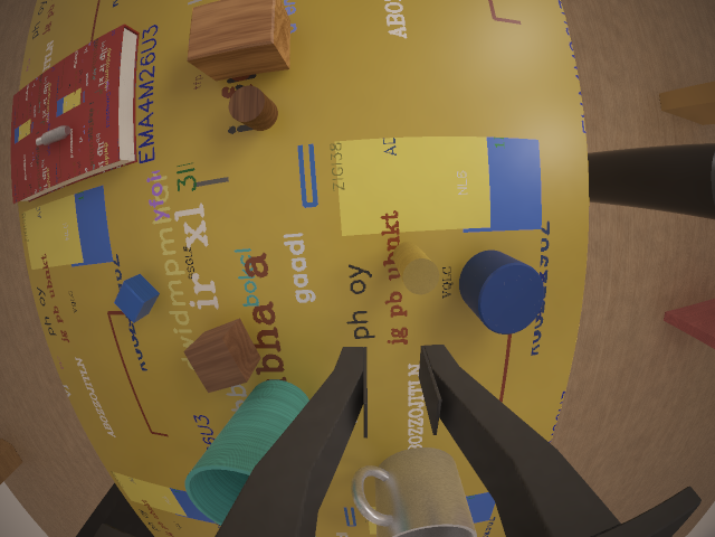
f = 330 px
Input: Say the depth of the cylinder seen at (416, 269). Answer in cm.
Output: Roughly 17 cm from the viewpoint.
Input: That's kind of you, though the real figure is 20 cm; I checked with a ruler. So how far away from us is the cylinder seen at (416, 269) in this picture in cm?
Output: The answer is 20 cm.
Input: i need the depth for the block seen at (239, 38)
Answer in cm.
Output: 18 cm from the camera.
